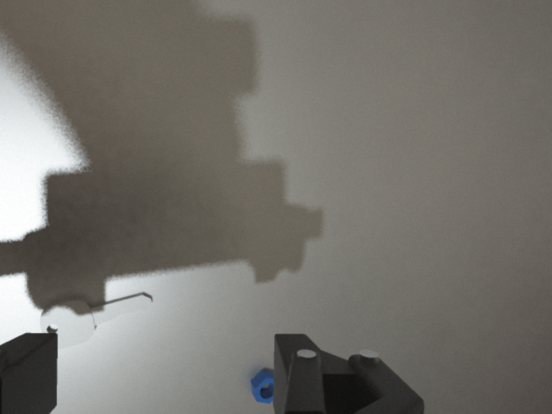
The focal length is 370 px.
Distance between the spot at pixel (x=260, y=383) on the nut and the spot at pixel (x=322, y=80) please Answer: about 151 mm
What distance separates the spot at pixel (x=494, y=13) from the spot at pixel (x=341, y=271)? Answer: about 172 mm
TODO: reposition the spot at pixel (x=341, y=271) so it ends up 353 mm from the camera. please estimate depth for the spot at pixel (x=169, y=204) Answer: about 156 mm
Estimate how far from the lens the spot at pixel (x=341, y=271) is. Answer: about 199 mm
